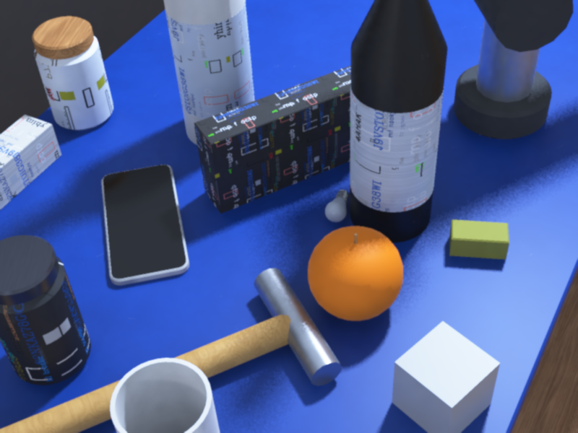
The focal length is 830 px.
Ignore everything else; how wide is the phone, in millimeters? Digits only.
70
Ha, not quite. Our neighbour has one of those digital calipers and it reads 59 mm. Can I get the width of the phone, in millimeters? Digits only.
59
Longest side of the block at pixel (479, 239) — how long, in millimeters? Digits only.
43
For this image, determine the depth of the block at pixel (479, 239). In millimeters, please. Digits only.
618
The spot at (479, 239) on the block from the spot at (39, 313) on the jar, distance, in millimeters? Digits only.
315
